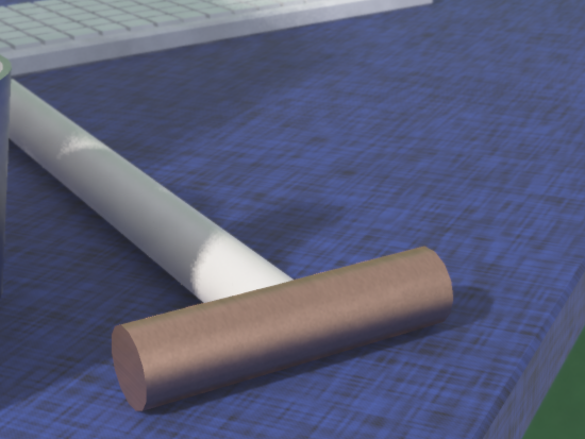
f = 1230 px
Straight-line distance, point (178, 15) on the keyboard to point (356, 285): 44 centimetres.
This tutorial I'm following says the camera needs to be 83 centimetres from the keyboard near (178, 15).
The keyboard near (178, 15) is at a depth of 80 centimetres.
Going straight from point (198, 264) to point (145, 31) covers 38 centimetres.
